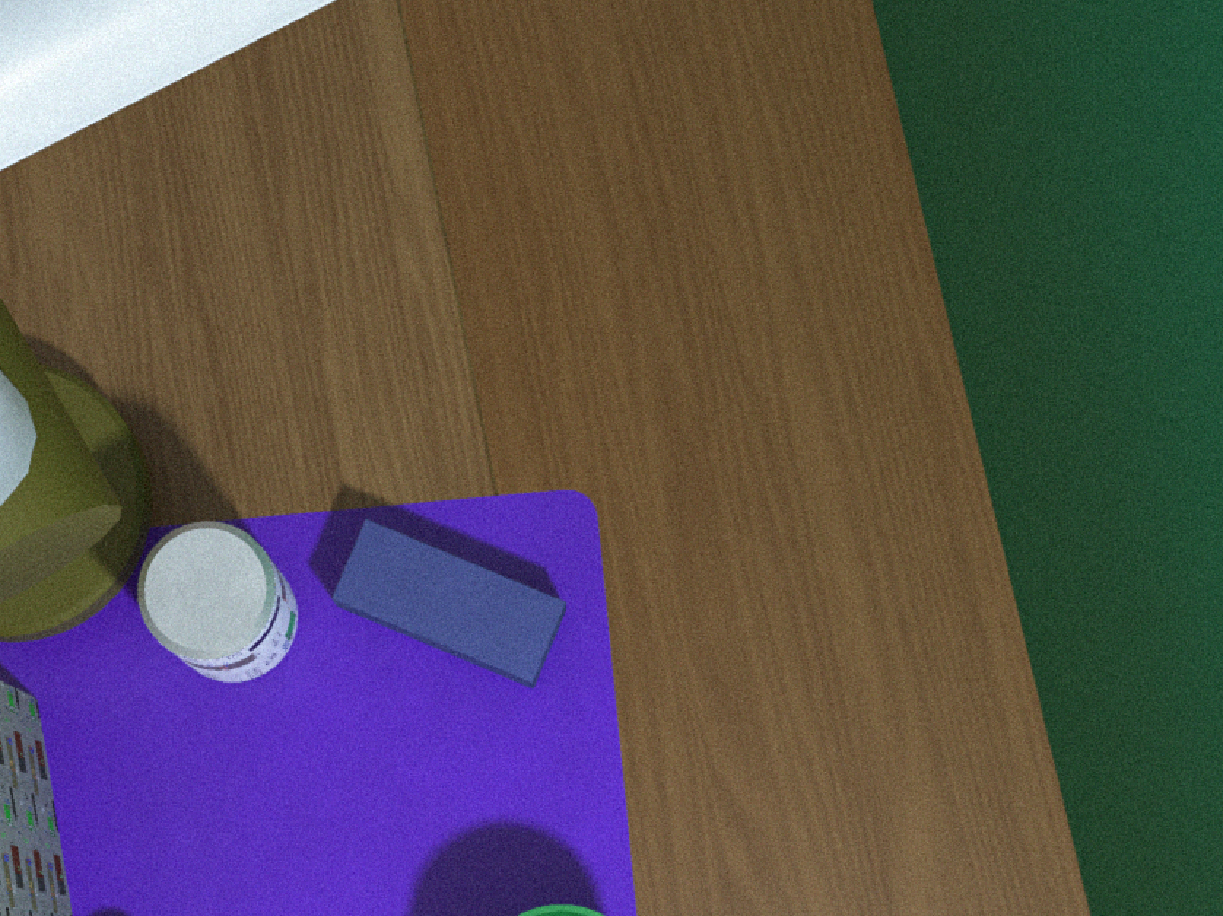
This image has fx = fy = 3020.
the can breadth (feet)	0.2
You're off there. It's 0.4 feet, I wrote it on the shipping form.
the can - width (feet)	0.4
